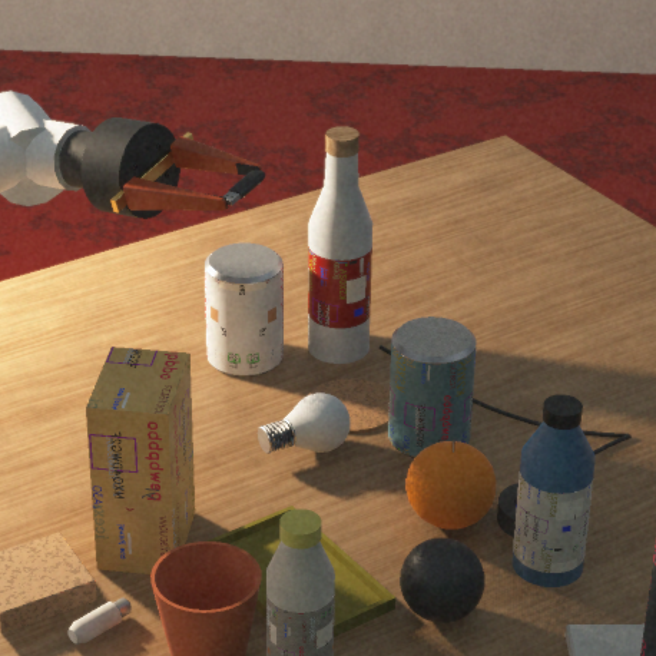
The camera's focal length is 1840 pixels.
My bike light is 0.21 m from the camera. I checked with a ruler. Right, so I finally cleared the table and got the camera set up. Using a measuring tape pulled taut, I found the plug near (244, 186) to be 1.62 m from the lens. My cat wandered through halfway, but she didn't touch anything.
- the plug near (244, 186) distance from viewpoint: 1.62 m.
